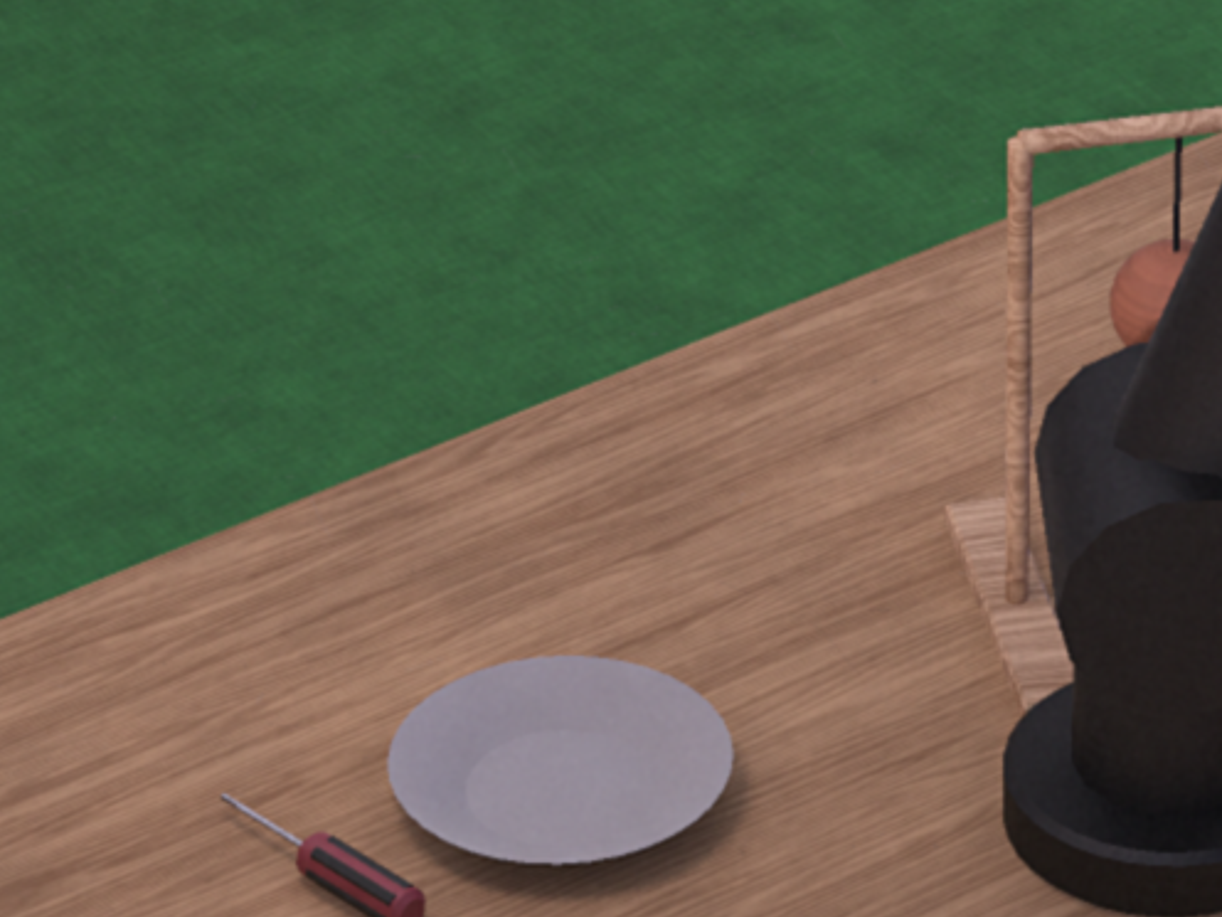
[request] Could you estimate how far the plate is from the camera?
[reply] roughly 2.84 m
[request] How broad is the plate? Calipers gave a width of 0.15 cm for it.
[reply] About 0.15 m, going by the photo. Is 0.15 cm a typo?
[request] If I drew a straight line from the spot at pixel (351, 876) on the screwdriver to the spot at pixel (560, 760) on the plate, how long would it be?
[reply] roughly 0.13 m
